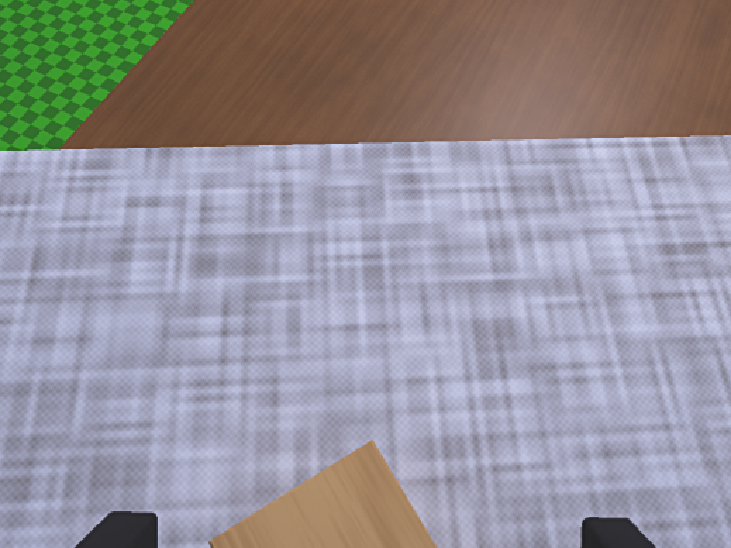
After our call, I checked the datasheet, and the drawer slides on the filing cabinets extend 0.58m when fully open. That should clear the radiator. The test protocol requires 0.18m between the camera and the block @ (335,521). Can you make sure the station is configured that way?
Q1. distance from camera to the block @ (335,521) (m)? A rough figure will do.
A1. 0.16m, roughly.

